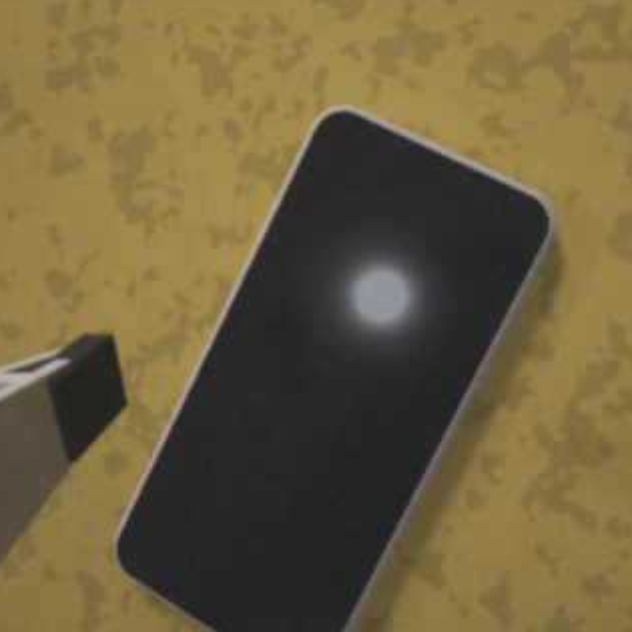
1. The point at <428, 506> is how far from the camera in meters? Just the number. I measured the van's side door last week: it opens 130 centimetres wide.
0.137
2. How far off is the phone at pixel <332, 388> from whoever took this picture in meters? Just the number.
0.134
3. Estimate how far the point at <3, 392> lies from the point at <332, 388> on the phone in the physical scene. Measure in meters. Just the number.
0.075
